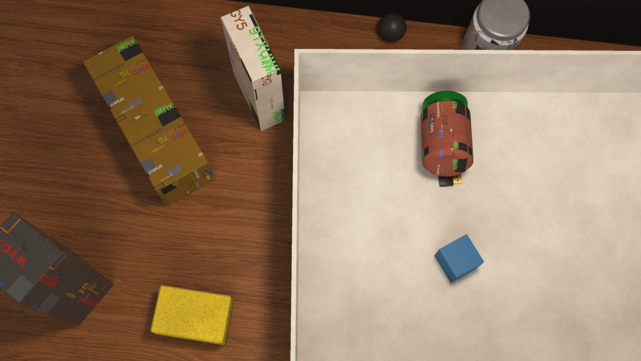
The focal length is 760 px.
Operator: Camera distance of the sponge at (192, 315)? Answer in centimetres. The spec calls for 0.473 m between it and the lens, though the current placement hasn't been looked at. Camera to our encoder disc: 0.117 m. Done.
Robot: about 92.6 centimetres
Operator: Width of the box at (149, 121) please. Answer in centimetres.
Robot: about 7.3 centimetres
